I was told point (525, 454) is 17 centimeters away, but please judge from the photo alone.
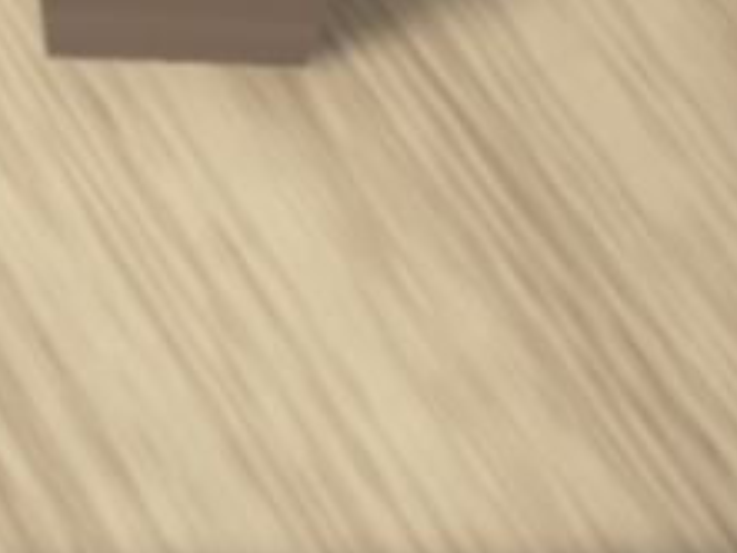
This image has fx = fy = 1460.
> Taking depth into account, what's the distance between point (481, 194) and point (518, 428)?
3.2 centimeters
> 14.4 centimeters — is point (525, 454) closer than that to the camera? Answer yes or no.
No
